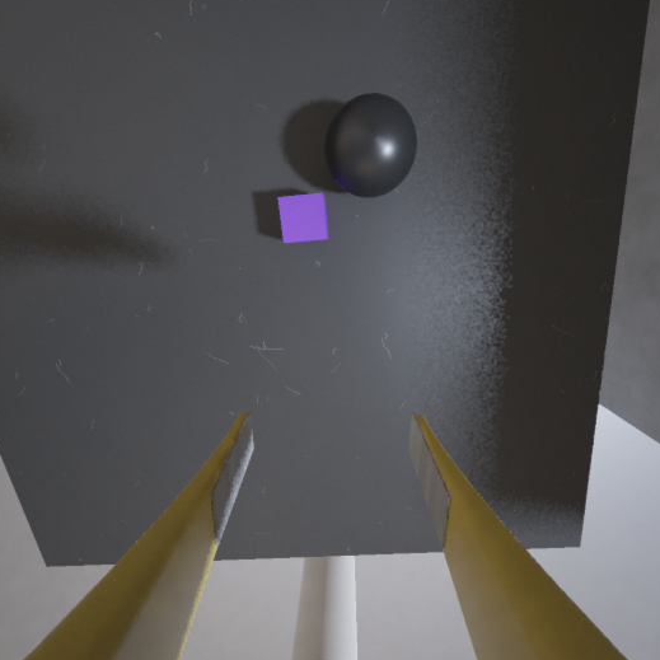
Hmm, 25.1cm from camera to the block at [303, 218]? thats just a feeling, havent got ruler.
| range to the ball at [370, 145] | 21cm |
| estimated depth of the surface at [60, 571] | 133.4cm |
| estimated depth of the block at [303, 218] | 25.5cm |
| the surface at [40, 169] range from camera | 28.6cm |
